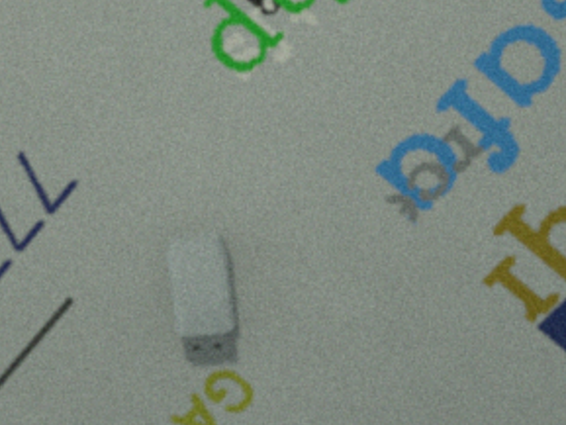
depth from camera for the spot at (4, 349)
~27 centimetres
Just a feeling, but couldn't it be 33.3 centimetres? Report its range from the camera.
~27 centimetres
